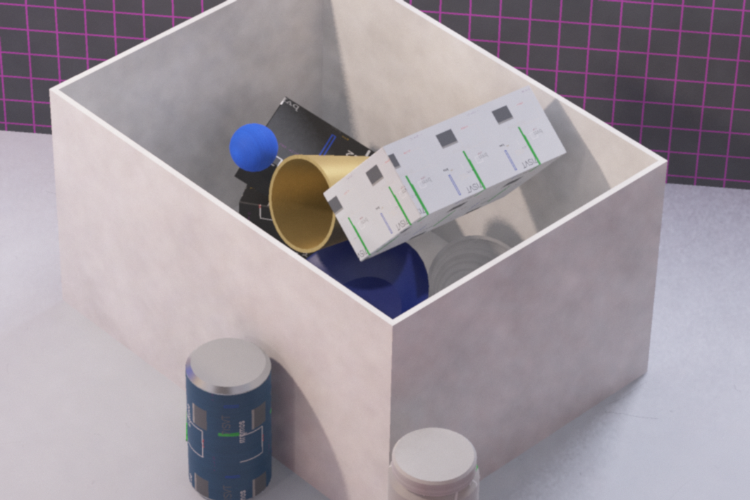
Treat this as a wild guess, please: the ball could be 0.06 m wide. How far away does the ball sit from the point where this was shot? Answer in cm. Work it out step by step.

Real span ≈ 3.9 cm
Endpoints: (230, 147), (277, 147)
Span in pixels = 277 − 230 = 47 px
Focal length ≈ 3060 px
Depth = focal length × real span ÷ span in pixels = 3060 × 3.9 ÷ 47 = 253.9 cm
